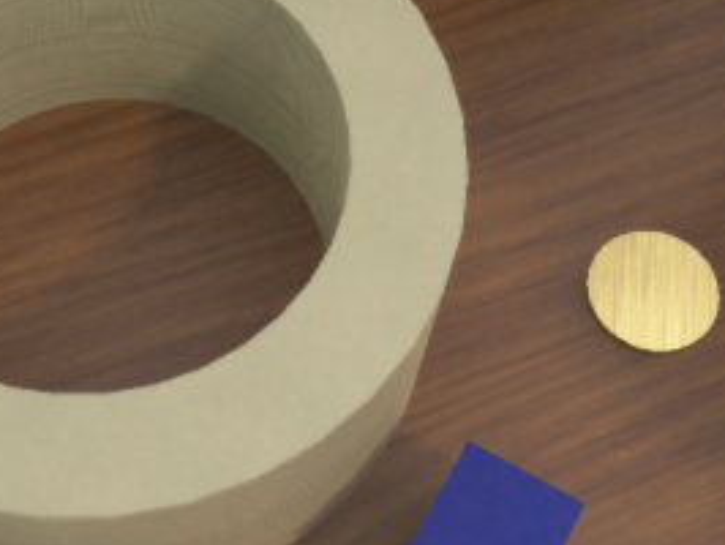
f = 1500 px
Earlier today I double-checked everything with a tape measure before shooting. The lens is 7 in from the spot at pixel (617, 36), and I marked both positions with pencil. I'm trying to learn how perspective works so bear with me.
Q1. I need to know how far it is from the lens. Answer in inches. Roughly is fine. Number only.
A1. 7

